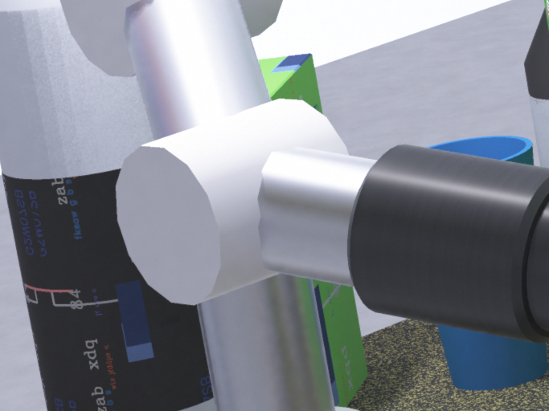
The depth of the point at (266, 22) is 1.87 m.
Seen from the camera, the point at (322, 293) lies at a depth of 2.02 m.
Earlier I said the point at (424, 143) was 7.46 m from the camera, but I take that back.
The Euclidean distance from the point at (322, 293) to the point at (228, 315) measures 0.17 m.
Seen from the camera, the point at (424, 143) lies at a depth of 6.84 m.
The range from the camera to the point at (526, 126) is 6.83 m.
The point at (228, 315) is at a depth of 1.86 m.
